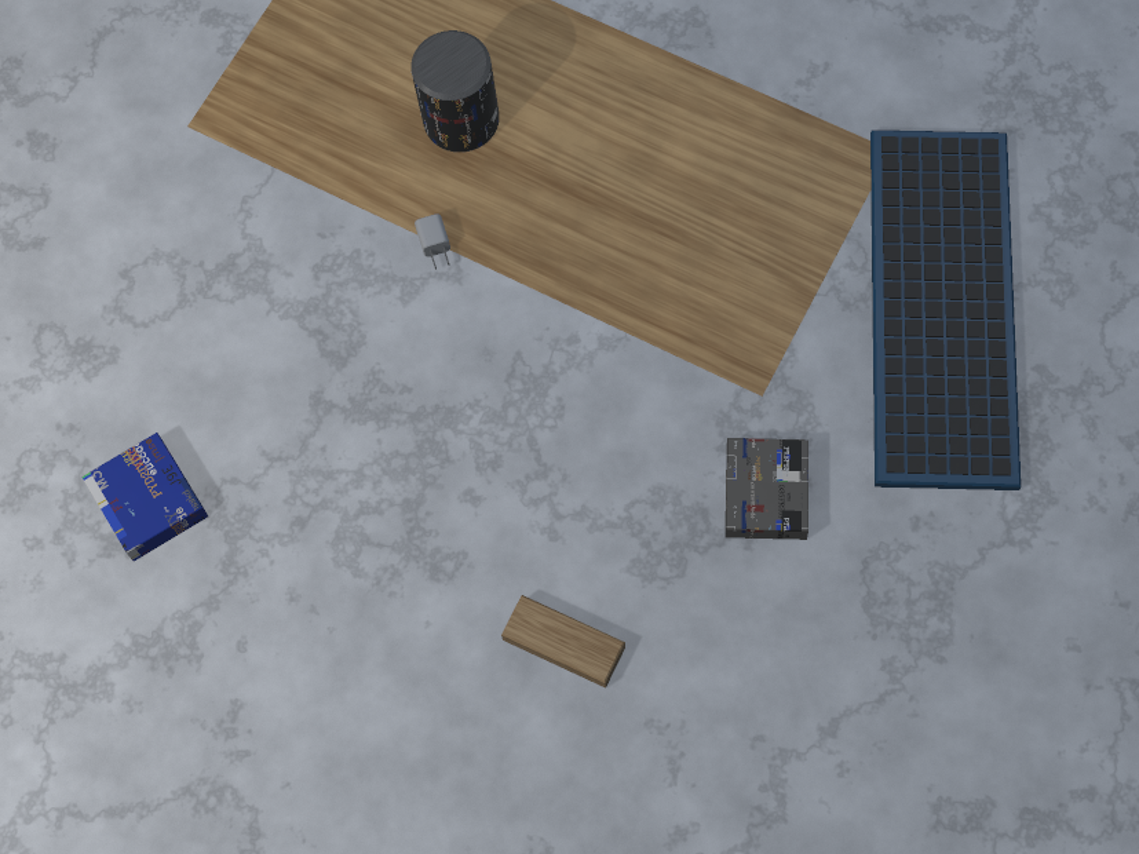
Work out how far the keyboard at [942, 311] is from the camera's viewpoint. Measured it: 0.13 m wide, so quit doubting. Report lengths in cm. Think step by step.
Real size ≈ 13.0 cm (given)
Opposite edges: (873, 310), (1012, 309)
Size in the image = sqrt((1012 - 873)^2 + (310 - 309)^2) = 139 px
Focal length ≈ 2090 px
Depth = focal length * real size / size in the image = 2090 * 13.0 / 139 = 195.5 cm
